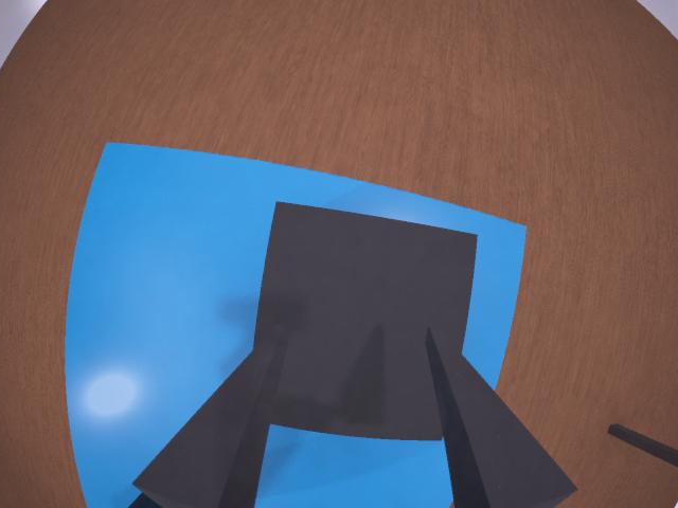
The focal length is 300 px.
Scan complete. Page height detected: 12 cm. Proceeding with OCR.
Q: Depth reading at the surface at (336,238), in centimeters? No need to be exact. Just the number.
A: 23
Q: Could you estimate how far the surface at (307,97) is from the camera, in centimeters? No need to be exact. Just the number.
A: 118
